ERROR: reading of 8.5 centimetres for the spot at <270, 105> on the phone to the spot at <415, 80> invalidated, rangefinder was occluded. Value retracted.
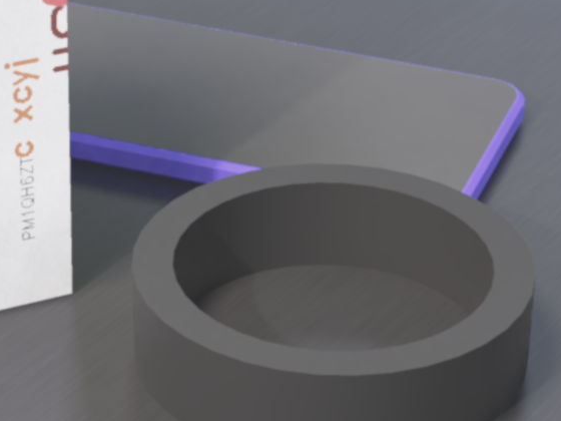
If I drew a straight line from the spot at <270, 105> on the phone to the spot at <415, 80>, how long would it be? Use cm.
4.4
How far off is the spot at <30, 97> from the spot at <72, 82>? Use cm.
11.3
